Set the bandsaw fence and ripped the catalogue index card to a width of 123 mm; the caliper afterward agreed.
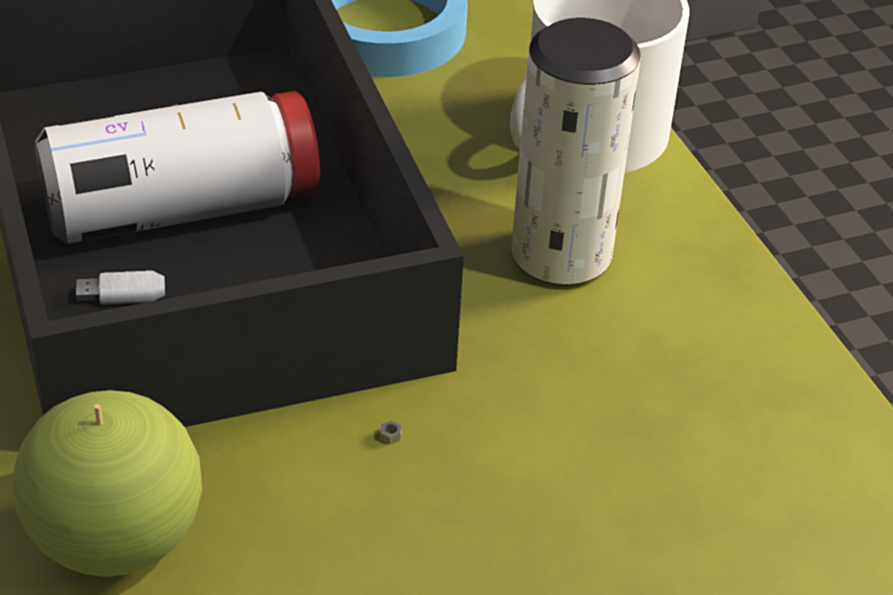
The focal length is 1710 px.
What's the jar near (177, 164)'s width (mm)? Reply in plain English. I'd put it at 60 mm.
